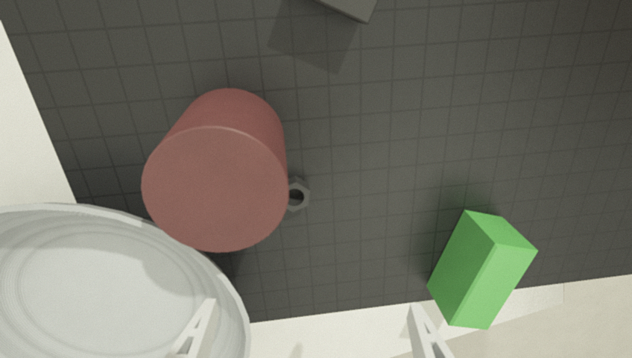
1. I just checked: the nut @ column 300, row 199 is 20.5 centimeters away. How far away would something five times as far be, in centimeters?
102.5 centimeters
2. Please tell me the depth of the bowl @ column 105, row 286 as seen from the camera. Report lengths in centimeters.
21.7 centimeters
